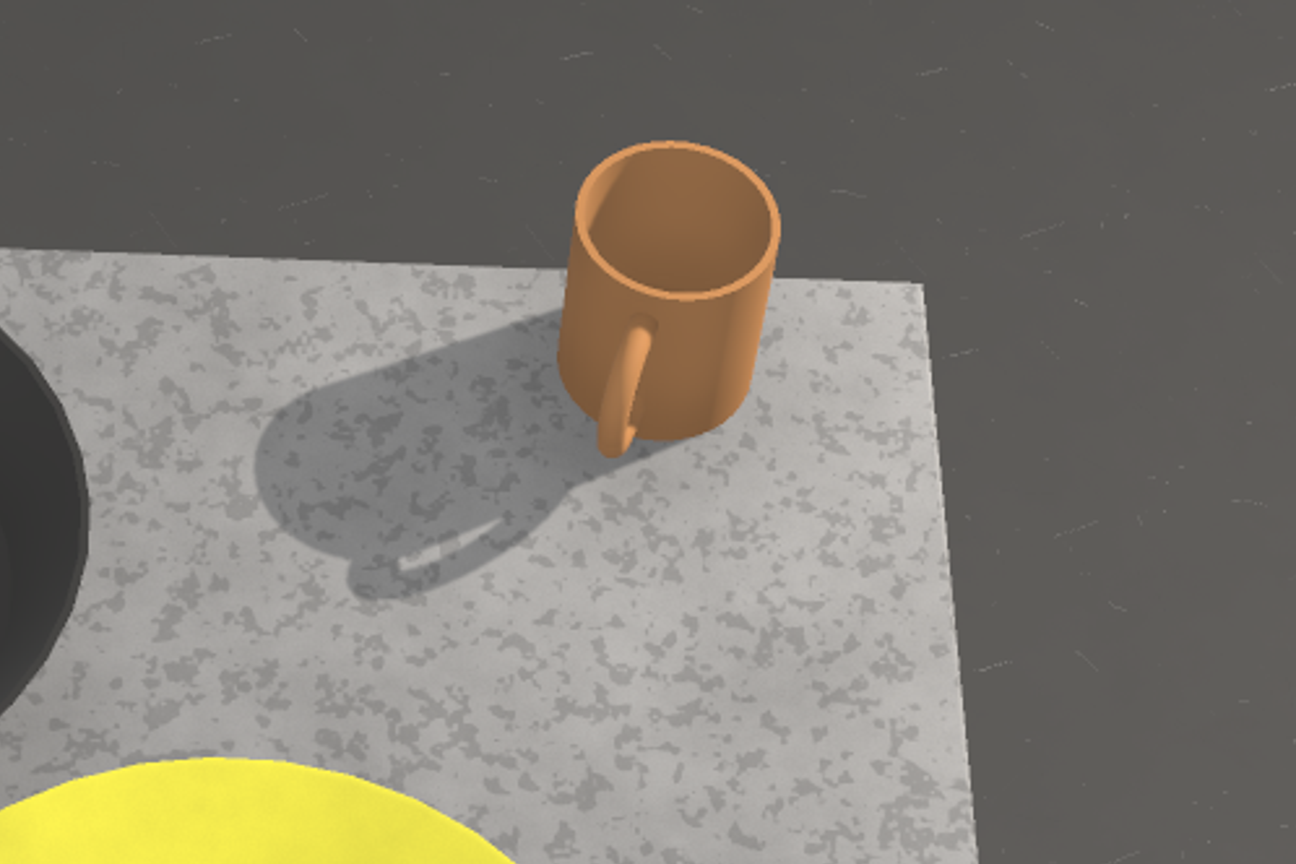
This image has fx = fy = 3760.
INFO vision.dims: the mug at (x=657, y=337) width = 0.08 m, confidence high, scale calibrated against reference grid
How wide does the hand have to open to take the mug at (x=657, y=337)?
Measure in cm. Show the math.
Real span = 8.0 cm (your figure)
No estimate is needed, so the answer is 8.0 cm.
